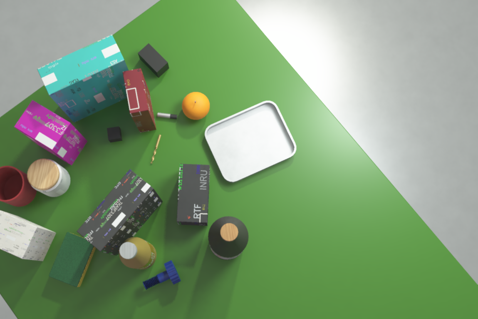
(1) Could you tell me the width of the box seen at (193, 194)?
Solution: 6.3 centimeters.
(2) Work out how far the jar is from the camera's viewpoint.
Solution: 131.9 centimeters.
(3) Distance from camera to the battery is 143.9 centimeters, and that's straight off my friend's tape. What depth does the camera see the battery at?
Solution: 143.9 centimeters.
